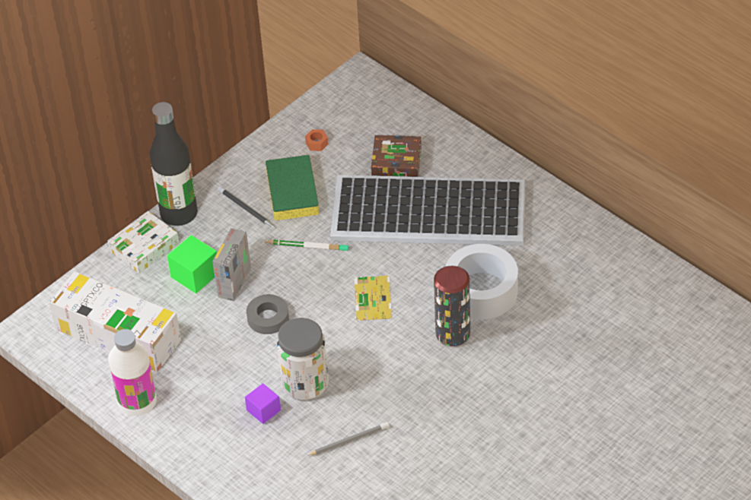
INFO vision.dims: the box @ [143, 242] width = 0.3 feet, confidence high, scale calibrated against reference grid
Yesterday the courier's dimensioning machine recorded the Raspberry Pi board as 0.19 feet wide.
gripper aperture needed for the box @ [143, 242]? 0.3 feet.
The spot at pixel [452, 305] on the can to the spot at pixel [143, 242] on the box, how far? 1.7 feet.
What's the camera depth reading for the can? 11.1 feet.
